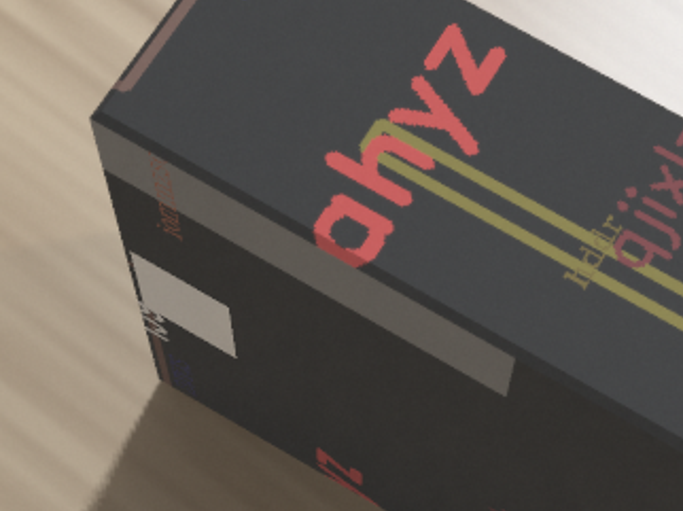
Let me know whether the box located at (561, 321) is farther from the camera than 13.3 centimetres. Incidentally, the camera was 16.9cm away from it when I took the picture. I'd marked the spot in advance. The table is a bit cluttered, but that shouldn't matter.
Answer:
Yes.
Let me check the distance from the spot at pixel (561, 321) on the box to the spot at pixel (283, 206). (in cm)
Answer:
Around 2.5 centimetres.
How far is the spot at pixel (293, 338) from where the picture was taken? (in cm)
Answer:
Around 19.8 centimetres.
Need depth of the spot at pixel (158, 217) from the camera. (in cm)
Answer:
Around 19 centimetres.
